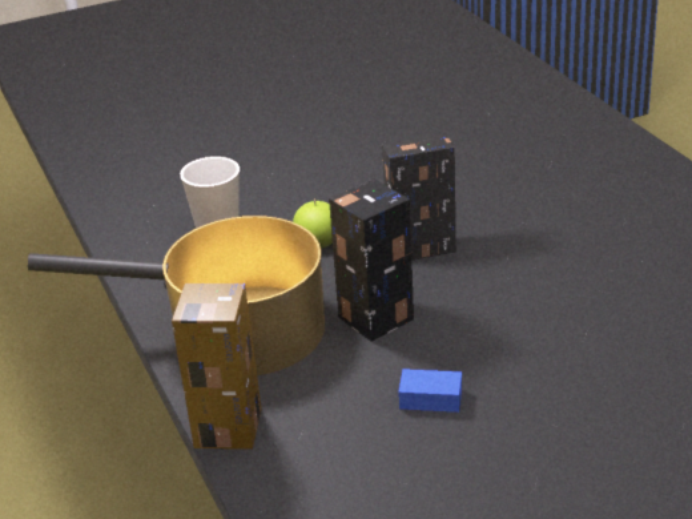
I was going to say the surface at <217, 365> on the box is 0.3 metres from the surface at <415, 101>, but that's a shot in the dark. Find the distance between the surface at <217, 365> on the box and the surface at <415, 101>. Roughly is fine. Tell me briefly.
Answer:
approx 0.9 metres
